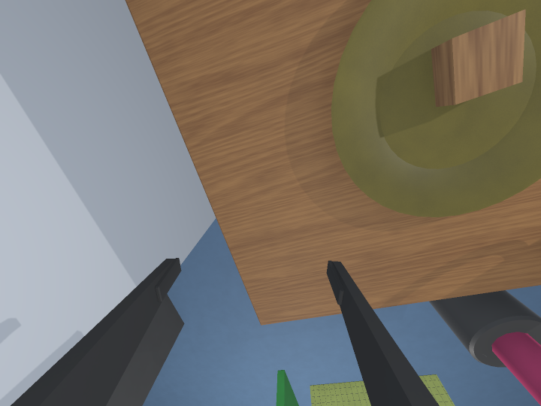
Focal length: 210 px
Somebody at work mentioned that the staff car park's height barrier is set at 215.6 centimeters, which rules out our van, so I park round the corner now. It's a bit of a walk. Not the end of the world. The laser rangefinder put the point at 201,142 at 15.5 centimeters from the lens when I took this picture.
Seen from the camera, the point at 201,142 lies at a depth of 15.5 centimeters.
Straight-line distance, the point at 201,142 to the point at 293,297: 16.4 centimeters.
